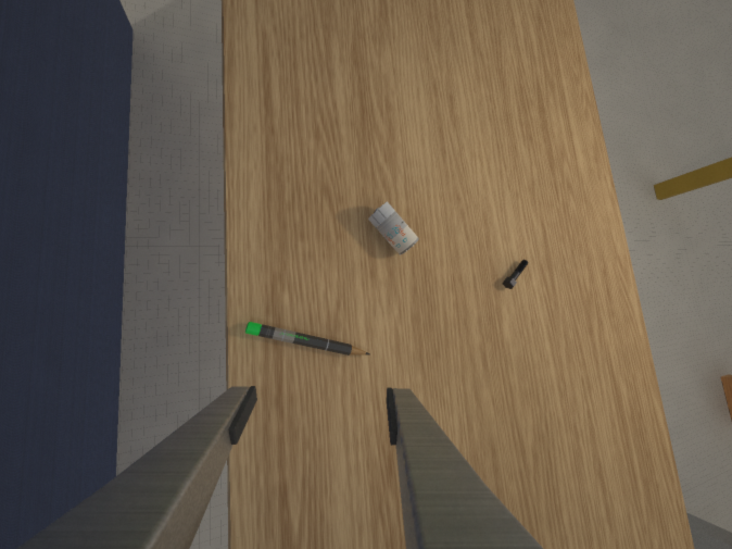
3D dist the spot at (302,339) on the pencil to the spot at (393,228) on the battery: 13.4 cm
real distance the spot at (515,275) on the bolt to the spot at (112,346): 98.6 cm
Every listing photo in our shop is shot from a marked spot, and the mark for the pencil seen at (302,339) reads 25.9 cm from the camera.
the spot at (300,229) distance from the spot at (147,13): 131.5 cm
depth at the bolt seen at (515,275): 34.7 cm
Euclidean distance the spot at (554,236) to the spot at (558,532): 34.2 cm
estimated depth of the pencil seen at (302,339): 25.9 cm
